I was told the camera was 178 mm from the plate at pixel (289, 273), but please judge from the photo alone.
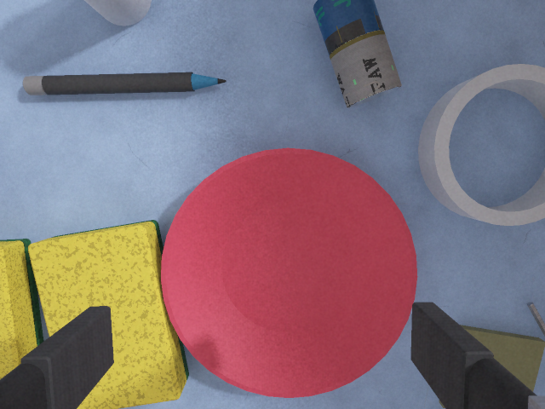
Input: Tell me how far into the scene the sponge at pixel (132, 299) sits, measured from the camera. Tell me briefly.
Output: Around 218 mm.
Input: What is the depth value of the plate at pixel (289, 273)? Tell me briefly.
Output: Close to 237 mm.
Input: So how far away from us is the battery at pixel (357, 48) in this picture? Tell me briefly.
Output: The battery at pixel (357, 48) sits about 195 mm away.
